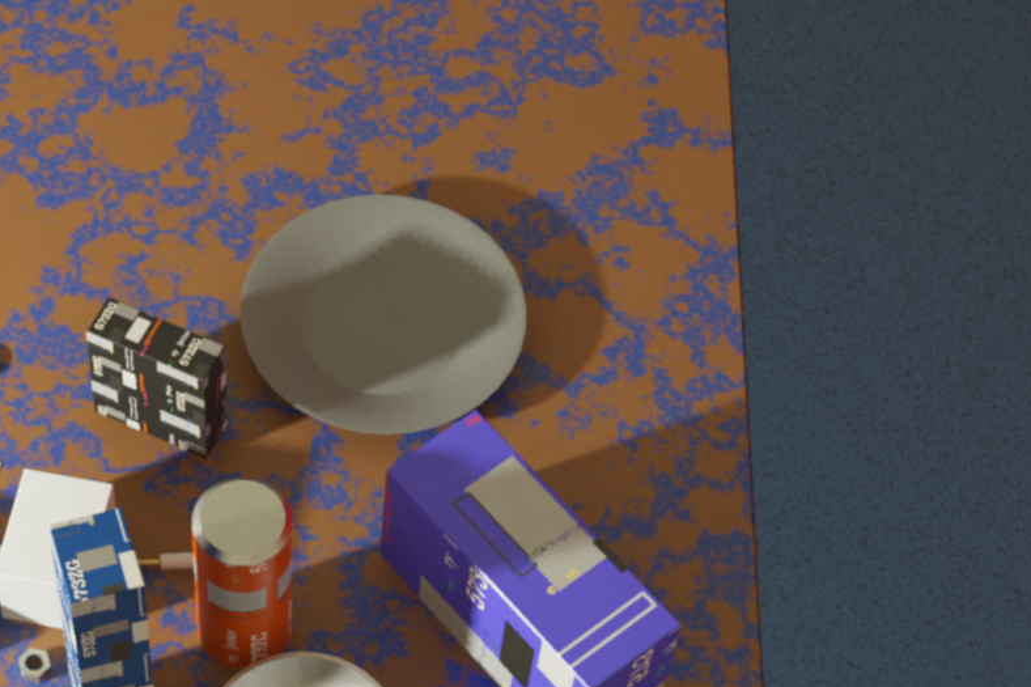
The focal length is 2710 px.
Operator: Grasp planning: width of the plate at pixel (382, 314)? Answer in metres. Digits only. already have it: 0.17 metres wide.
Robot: 0.17
